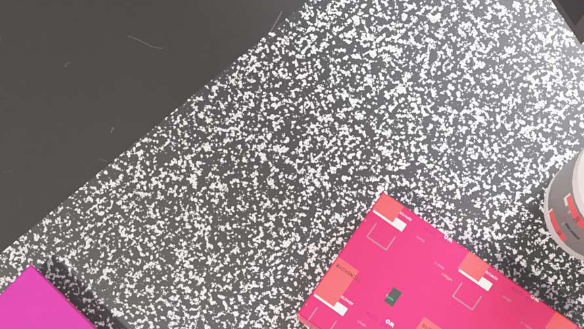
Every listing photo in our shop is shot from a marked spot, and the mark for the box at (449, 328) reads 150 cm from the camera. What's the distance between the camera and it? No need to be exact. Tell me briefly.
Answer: That's 150 cm.
